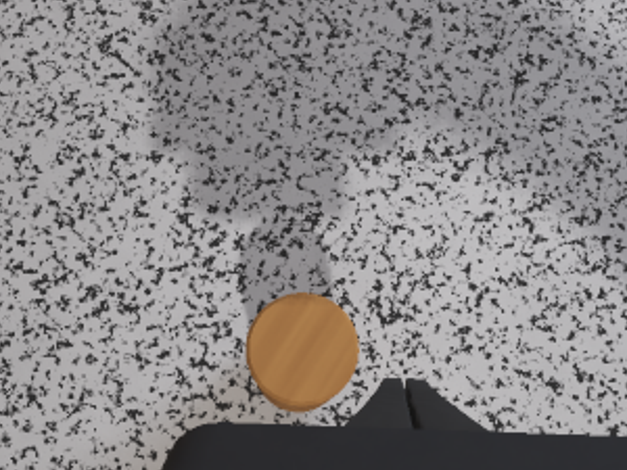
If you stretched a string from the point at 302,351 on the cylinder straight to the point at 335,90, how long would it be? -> About 15.2 cm.
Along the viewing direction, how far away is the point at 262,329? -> About 22.6 cm.
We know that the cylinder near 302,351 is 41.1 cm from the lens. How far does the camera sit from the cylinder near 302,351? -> 41.1 cm.
